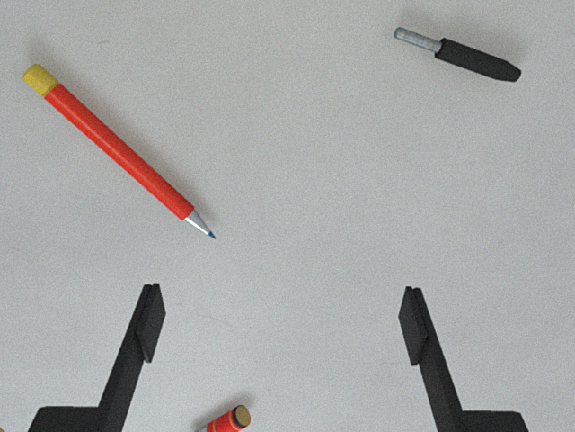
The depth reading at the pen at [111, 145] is 174 mm.
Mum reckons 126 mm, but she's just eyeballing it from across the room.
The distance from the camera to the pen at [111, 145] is 174 mm.
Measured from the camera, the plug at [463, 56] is 154 mm away.
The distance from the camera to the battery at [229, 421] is 280 mm.
